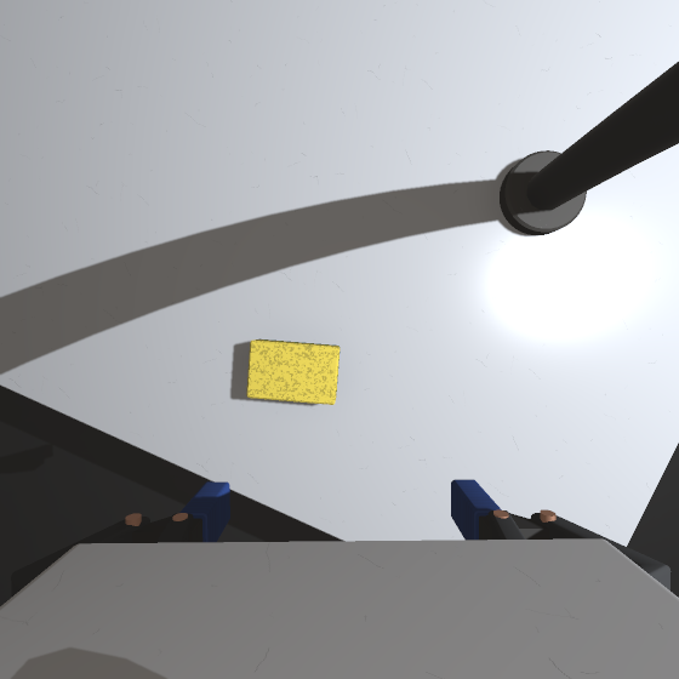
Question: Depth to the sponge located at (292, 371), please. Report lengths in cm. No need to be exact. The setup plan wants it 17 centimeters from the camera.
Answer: 43 centimeters

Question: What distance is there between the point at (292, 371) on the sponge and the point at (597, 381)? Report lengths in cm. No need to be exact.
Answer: 36 centimeters

